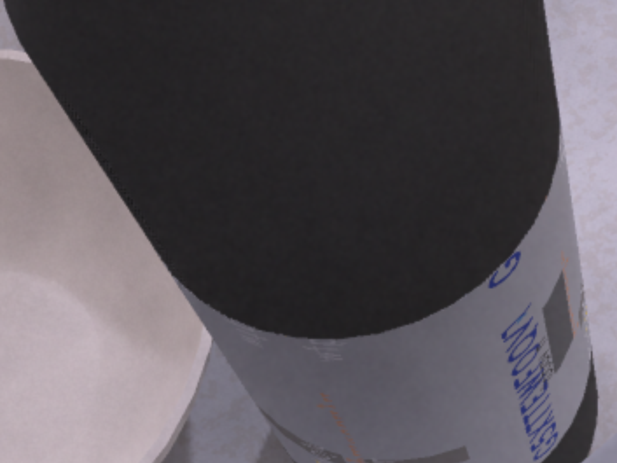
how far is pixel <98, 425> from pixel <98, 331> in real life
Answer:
About 3 cm.
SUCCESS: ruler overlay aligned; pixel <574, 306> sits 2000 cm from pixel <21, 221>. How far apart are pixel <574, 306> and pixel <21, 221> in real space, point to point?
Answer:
Roughly 20.4 cm. The 2000 cm figure must have the wrong number or unit.
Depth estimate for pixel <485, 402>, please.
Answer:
About 37.2 cm.
